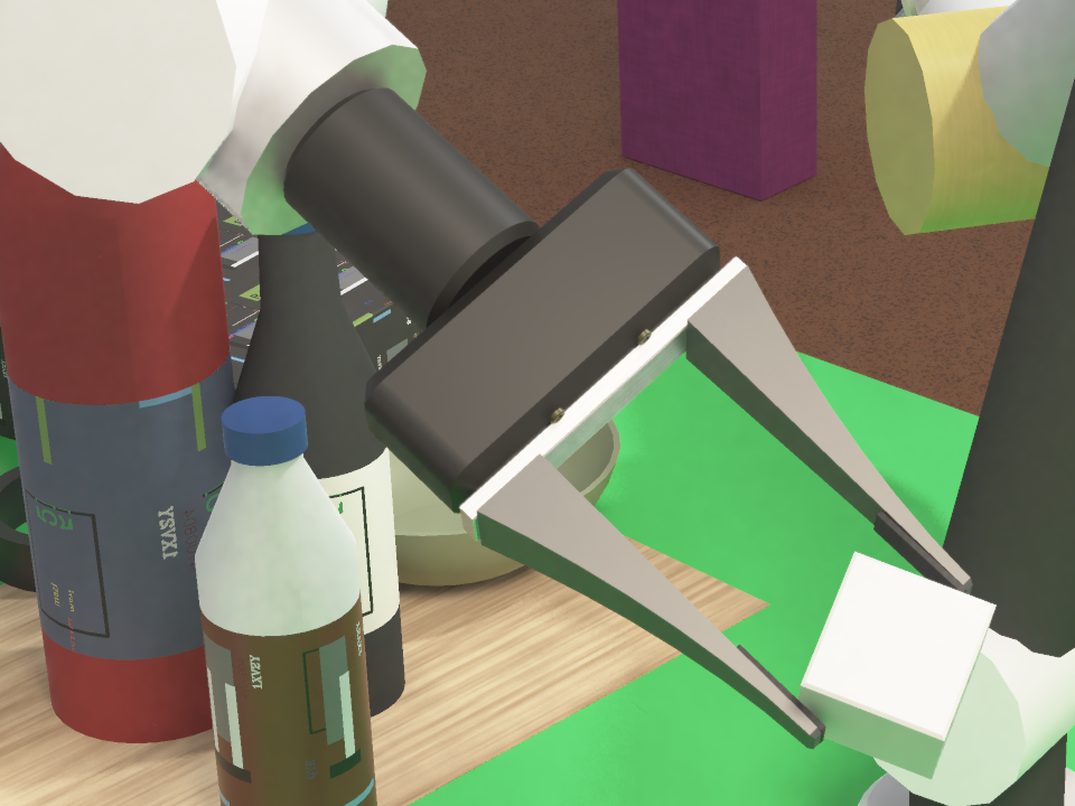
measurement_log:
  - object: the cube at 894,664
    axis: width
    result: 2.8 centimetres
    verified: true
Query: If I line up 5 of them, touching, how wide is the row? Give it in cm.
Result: 14 centimetres.
